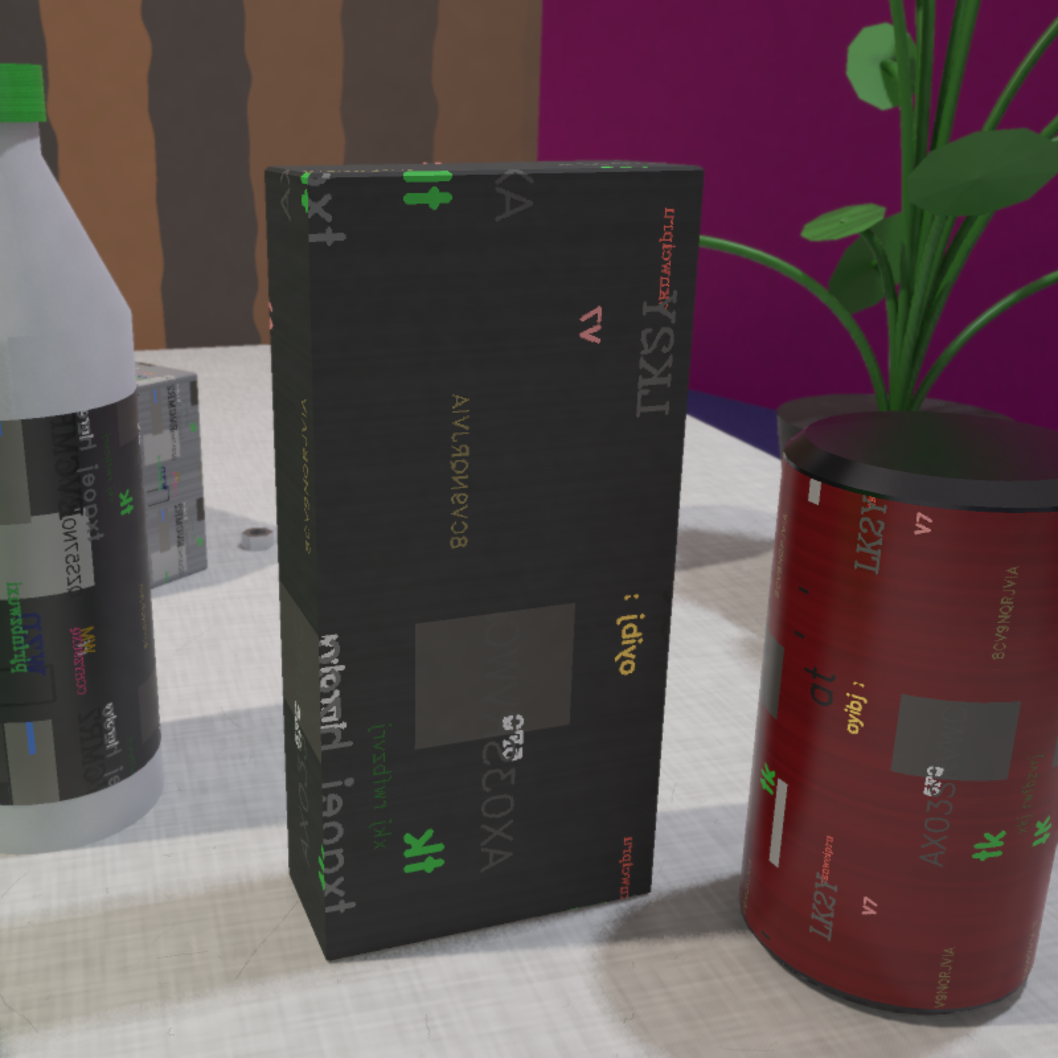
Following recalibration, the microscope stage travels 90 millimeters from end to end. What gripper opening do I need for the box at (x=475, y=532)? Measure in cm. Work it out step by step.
Distance from the camera ≈ 28.4 cm
Opposite edges: (278, 563), (674, 557)
Size in the image = √((674 − 278)² + (563 − 557)²) = 396 px
Focal length ≈ 1240 px
Physical size = distance from the camera × size in the image ÷ focal length = 28.4 × 396 ÷ 1240 = 9.1 cm
